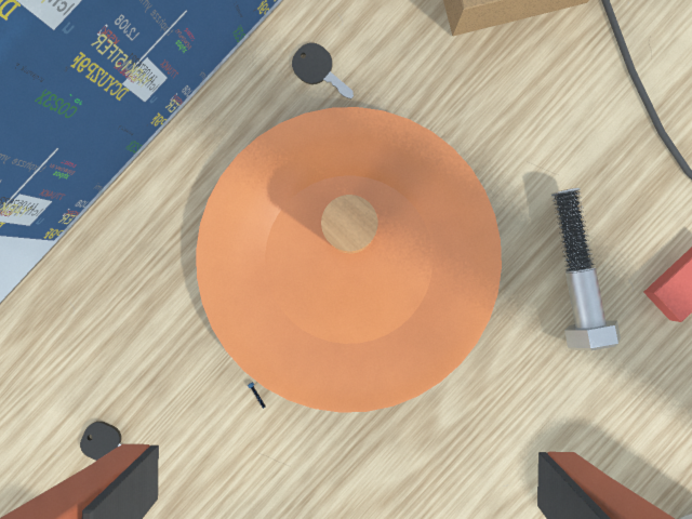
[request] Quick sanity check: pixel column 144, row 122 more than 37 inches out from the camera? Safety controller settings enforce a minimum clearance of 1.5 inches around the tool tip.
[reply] Yes
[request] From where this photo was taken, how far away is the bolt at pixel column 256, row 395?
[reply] 15.3 inches
